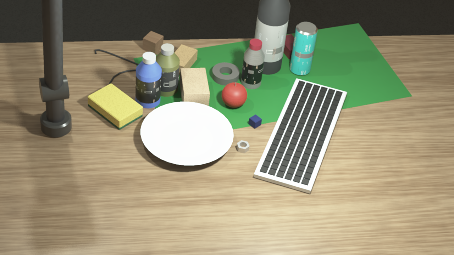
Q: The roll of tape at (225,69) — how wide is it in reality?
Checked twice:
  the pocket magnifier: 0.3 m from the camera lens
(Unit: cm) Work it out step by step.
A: Distance from the camera: about 229.3 cm
Edge pixels: (212, 72), (238, 75)
Span in the image = sqrt((238 - 212)^2 + (75 - 72)^2) = 26 px
Focal length: about 930 px
True span = distance from the camera * span in the image / focal length = 229.3 * 26 / 930 = 6.4 cm
